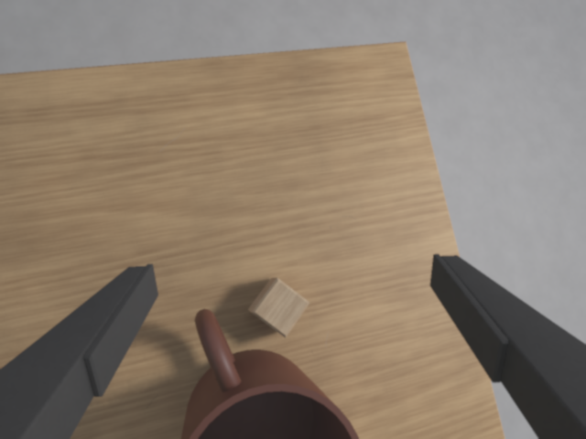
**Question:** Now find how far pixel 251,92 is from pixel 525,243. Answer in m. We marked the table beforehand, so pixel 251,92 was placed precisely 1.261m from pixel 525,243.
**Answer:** 1.261m

